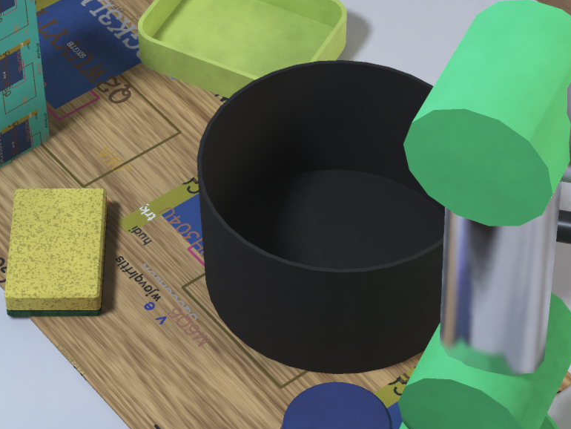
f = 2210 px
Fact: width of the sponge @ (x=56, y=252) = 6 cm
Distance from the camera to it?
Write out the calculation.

Actual size = 6.0 cm (your figure)
Edges: (9, 249), (104, 255)
Size in the image = √((104 − 9)² + (255 − 249)²) = 95 px
Depth = focal length × actual size ÷ size in the image = 2210 × 6.0 ÷ 95 = 139.6 cm
